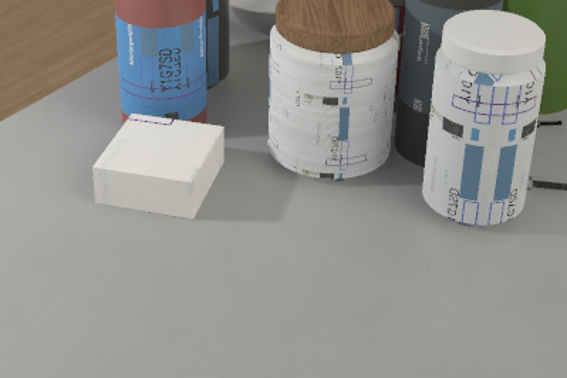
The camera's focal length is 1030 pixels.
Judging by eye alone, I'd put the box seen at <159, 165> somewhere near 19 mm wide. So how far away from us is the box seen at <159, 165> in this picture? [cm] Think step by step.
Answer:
True size ≈ 7.3 cm
Edge pixels: (101, 156), (217, 174)
Apparent size = √((217 − 101)² + (174 − 156)²) = 117 px
Distance = focal length × true size ÷ apparent size = 1030 × 7.3 ÷ 117 = 64.3 cm
